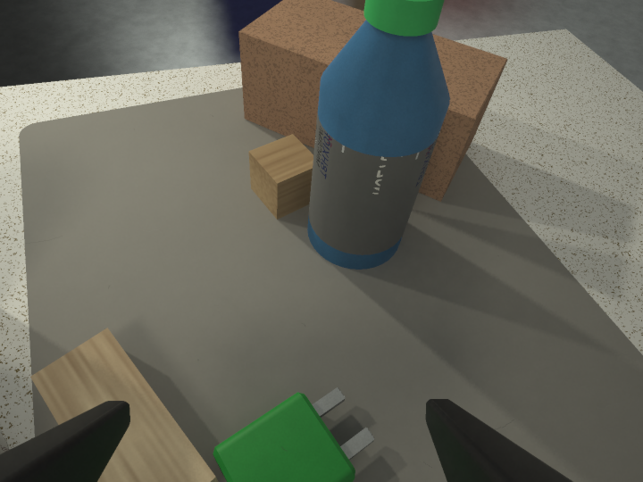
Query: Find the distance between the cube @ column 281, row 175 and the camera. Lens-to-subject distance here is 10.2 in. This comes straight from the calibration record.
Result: That's 10.2 in.
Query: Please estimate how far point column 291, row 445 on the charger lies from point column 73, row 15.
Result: 83.6 in
